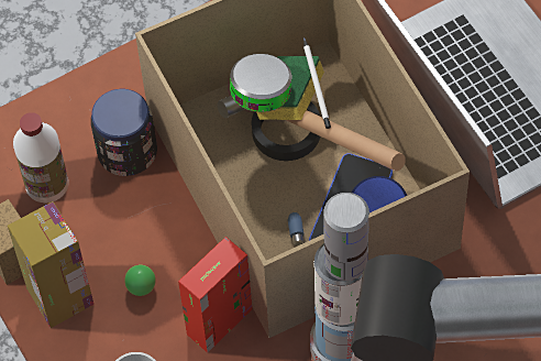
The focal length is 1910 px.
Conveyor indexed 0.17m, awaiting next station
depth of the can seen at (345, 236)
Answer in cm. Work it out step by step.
Physical size ≈ 5.0 cm
Opposite edges: (324, 236), (367, 236)
Size in the image = 367 − 324 = 43 px
Depth = focal length × physical size ÷ size in the image = 1910 × 5.0 ÷ 43 = 222.1 cm
